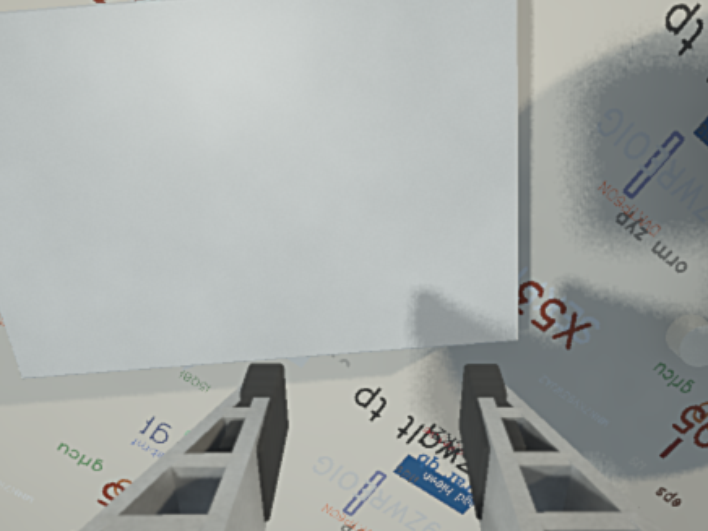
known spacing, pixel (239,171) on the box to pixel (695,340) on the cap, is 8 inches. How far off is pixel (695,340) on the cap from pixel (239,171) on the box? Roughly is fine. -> 8 inches
